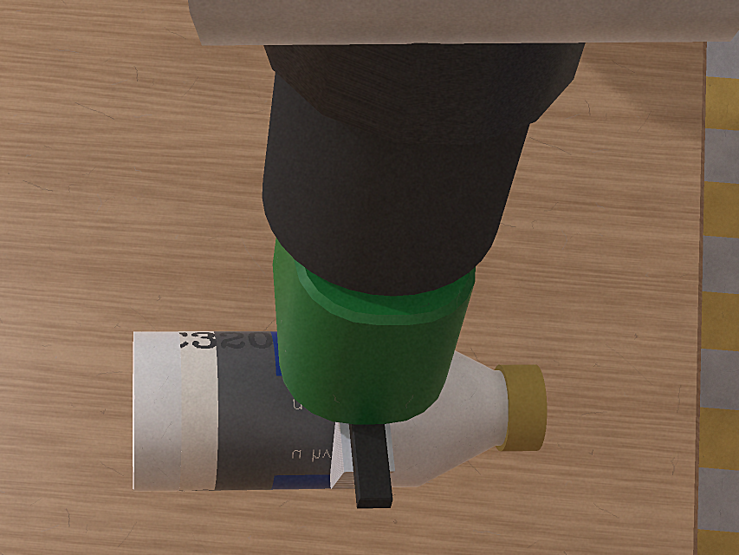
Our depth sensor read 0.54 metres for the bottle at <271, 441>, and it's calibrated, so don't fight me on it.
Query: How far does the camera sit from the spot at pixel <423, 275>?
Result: Depth: 0.453 metres.
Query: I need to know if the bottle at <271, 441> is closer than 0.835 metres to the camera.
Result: yes
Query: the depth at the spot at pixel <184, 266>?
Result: The camera is 0.718 metres from the spot at pixel <184, 266>.
